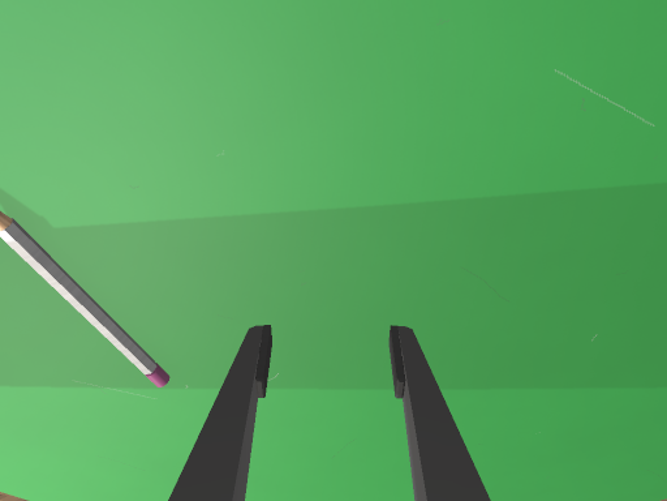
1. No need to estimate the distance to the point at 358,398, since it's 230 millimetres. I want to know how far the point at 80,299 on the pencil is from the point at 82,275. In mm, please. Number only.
8
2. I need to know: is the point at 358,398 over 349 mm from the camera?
No.
